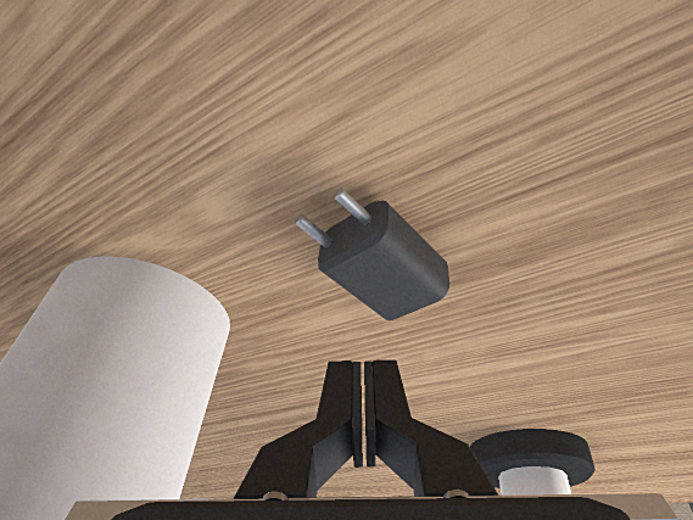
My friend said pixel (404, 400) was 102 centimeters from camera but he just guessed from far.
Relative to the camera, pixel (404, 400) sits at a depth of 11 centimeters.
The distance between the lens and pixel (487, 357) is 24 centimeters.
